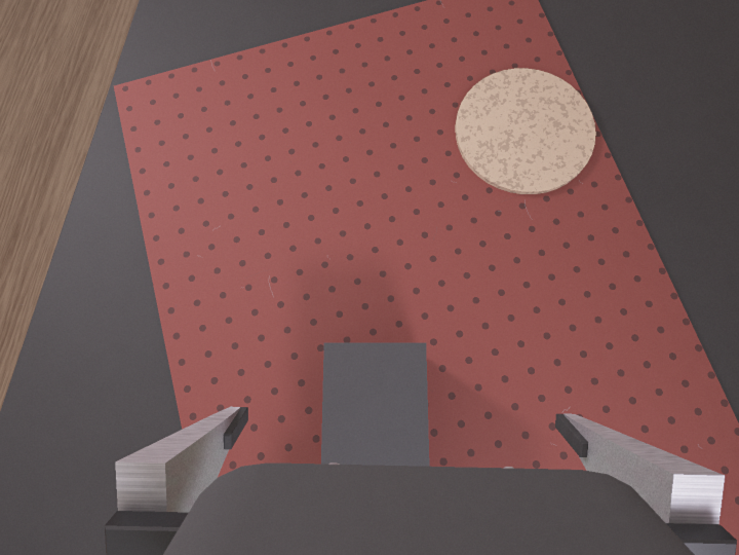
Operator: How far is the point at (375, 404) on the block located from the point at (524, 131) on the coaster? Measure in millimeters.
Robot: 206 mm.
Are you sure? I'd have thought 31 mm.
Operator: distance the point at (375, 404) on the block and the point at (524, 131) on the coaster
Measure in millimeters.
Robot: 206 mm.
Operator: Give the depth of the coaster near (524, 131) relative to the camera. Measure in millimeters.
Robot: 338 mm.
